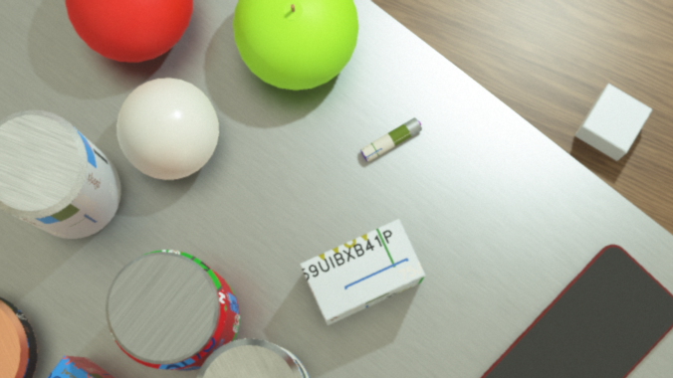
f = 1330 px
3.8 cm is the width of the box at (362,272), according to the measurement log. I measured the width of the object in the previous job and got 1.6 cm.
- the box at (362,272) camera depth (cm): 76.6
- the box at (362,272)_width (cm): 3.8
